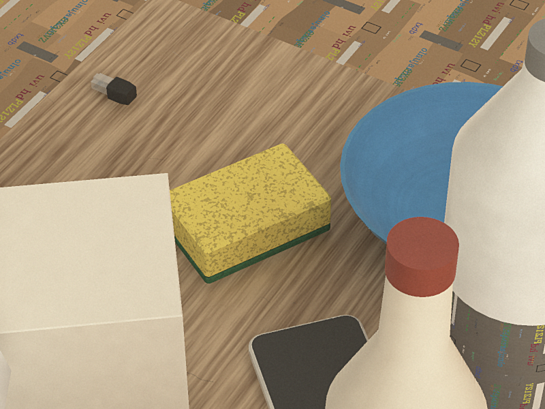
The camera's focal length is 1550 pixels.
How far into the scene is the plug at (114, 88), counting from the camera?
~114.1 cm.
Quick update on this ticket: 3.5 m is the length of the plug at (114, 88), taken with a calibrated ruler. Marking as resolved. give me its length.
It looks closer to 3.5 cm, so I'd double-check that 3.5 m.
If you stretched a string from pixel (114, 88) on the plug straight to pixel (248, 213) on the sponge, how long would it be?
~17.7 cm.
